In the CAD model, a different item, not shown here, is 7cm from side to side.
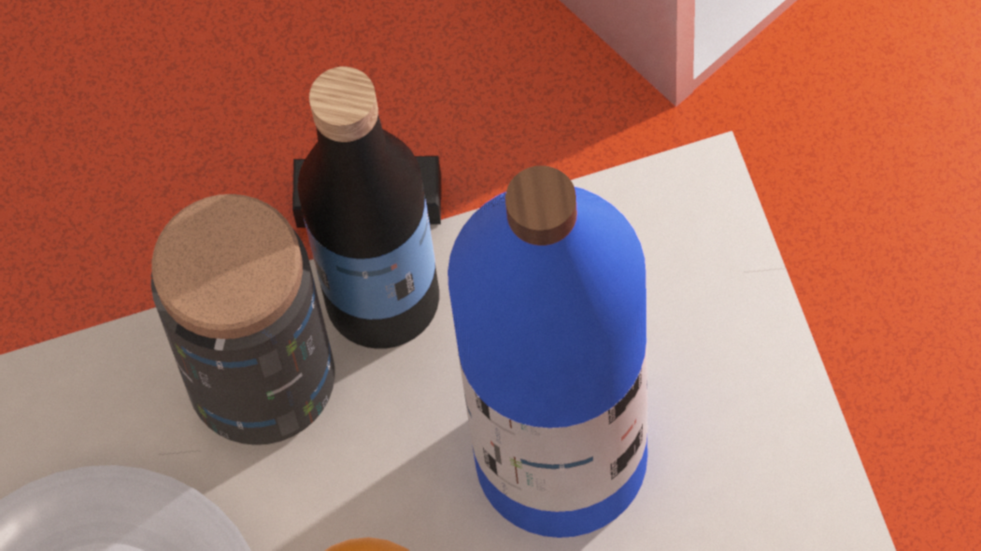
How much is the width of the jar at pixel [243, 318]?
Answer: roughly 7cm
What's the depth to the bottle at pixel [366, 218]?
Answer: roughly 150cm
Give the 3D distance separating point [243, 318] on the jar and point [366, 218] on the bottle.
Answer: roughly 8cm
